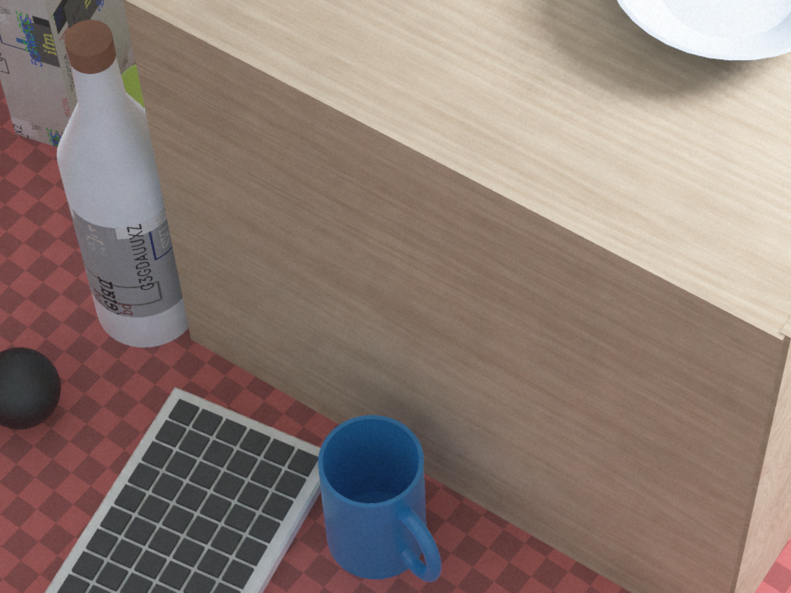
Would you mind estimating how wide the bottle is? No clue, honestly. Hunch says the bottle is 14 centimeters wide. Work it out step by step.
Depth ≈ 146.0 cm
Edge pixels: (66, 194), (157, 175)
Apparent span = sqrt((157 - 66)^2 + (194 - 175)^2) = 93 px
Focal length ≈ 2200 px
Physical span = depth * apparent span / focal length = 146.0 * 93 / 2200 = 6.2 cm
